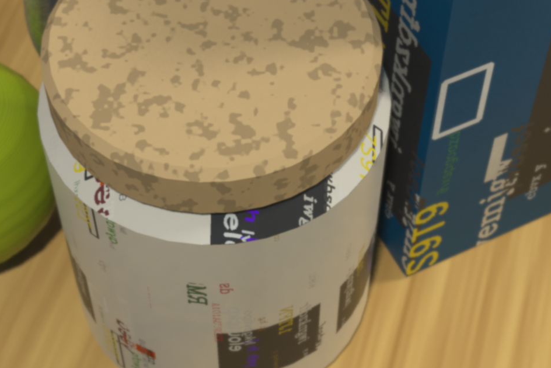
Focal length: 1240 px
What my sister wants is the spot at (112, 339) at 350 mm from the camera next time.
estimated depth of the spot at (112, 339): 317 mm
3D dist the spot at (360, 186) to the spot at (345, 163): 7 mm
